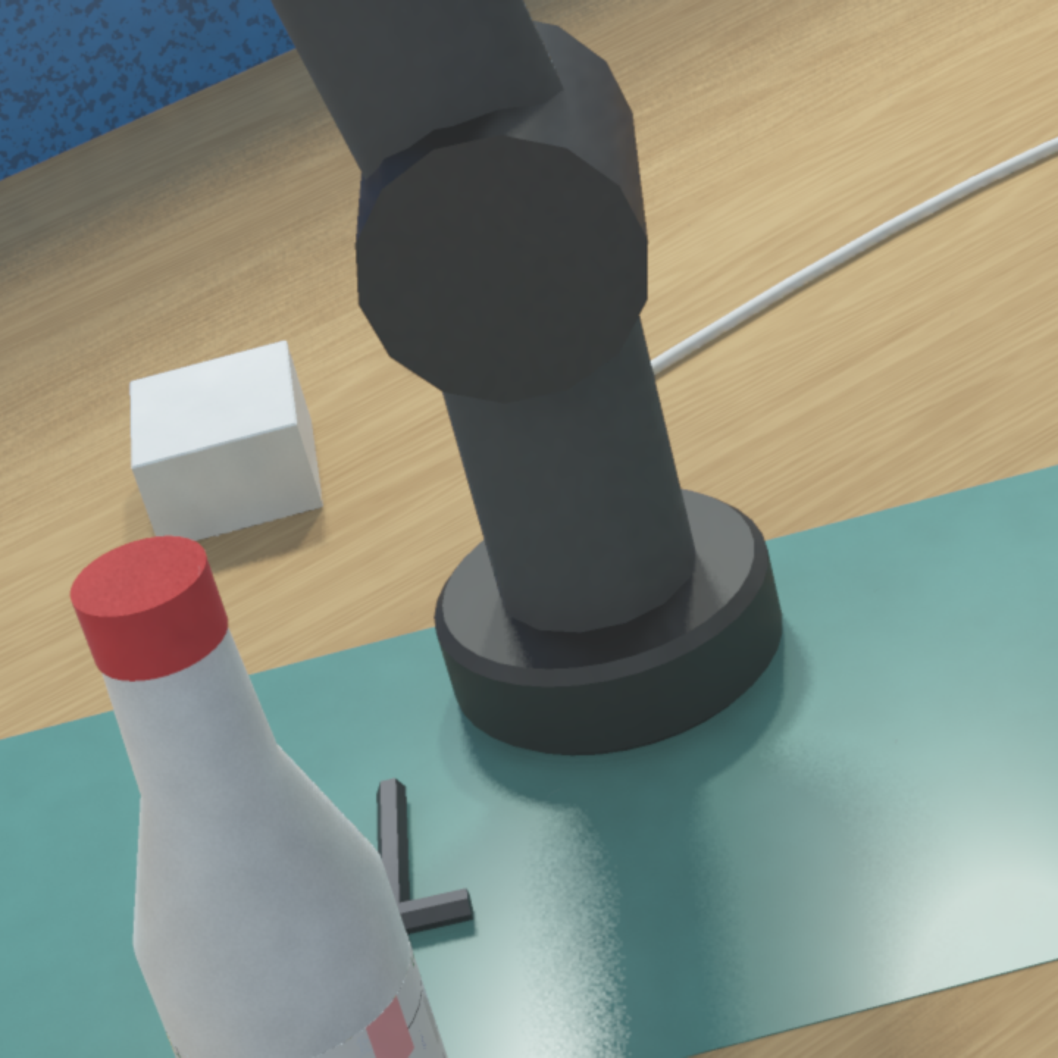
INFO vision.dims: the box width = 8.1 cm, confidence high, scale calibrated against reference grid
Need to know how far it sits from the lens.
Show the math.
Physical size ≈ 8.1 cm (from the question)
Edge pixels: (132, 469), (311, 422)
Size in the image = sqrt((311 - 132)^2 + (469 - 422)^2) = 185 px
Focal length ≈ 2780 px
Depth = focal length * physical size / size in the image = 2780 * 8.1 / 185 = 121.7 cm
